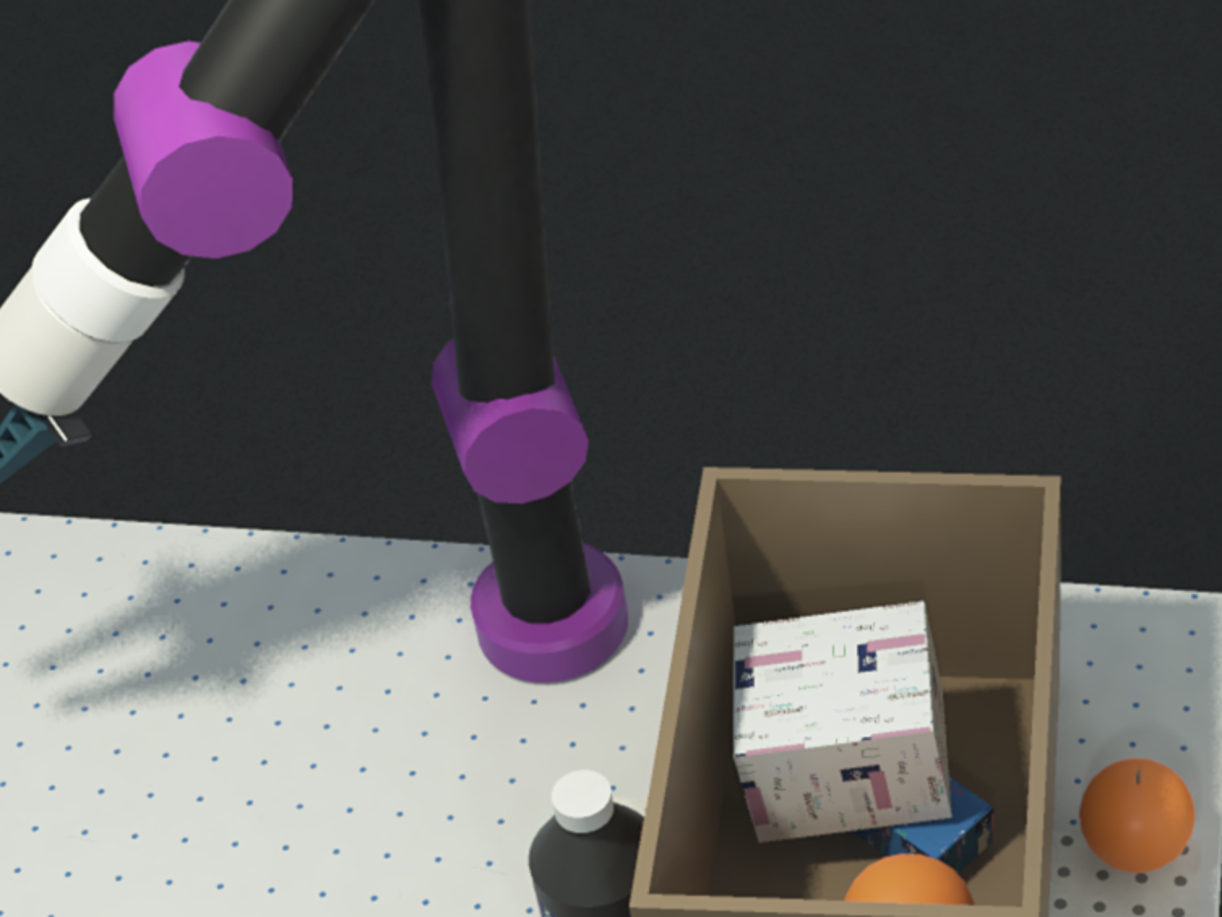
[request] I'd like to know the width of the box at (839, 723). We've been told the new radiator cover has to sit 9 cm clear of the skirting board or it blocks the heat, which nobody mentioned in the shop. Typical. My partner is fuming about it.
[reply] approximately 11 cm
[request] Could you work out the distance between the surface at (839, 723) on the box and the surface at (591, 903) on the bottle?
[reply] approximately 17 cm
